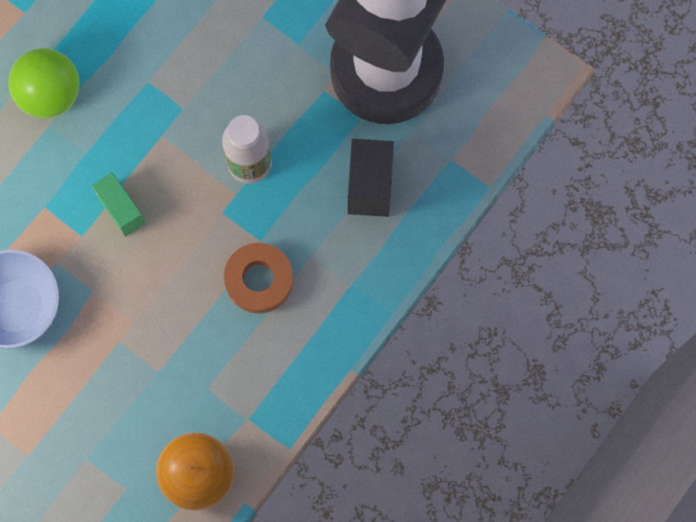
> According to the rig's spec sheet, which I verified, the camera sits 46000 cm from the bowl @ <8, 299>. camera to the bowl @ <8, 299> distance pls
That 46000 cm doesn't fit this picture. I'd estimate 164 cm.
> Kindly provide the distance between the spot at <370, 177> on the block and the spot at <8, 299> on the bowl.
Around 39 cm.
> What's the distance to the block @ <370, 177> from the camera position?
Around 160 cm.
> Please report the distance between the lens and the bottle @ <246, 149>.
Around 158 cm.
